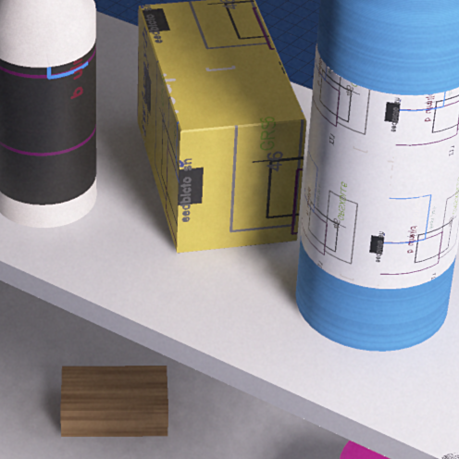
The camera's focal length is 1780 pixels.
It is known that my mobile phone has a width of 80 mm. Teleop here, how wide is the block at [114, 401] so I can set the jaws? It's about 47 mm across.
